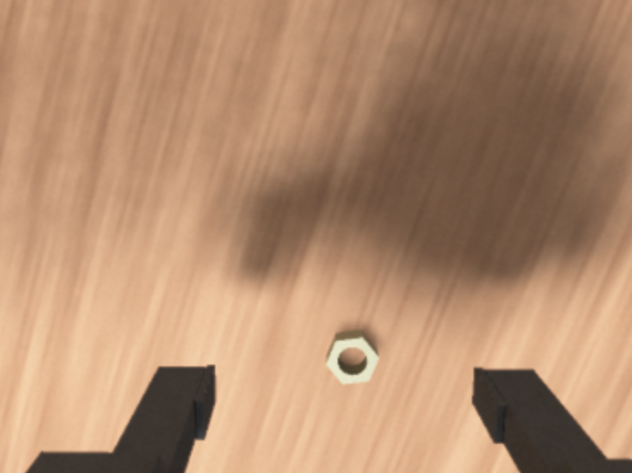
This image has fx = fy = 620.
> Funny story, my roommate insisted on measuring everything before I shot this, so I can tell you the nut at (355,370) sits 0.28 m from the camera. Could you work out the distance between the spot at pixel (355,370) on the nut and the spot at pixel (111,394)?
0.12 m
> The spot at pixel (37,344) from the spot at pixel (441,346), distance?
0.19 m
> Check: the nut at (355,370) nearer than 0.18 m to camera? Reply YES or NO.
NO
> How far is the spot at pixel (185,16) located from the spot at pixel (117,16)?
0.03 m
